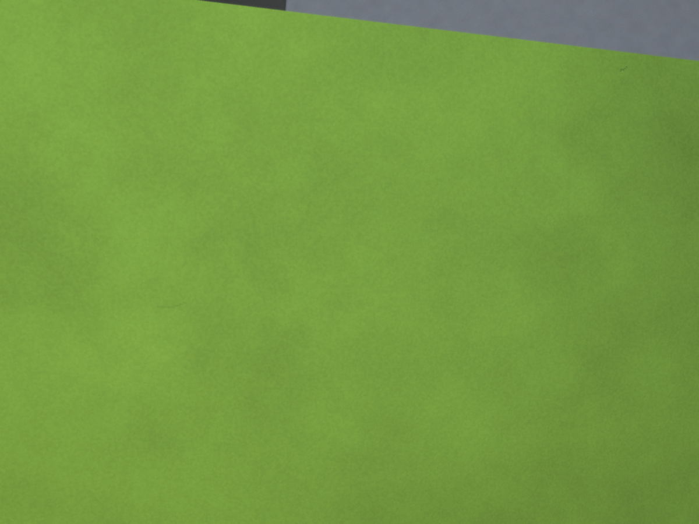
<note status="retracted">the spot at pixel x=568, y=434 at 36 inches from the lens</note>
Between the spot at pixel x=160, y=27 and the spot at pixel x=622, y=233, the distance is 4.9 inches.
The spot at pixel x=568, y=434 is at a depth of 7.8 inches.
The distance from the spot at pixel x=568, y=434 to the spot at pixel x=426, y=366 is 1.8 inches.
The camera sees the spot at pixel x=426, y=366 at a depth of 7.3 inches.
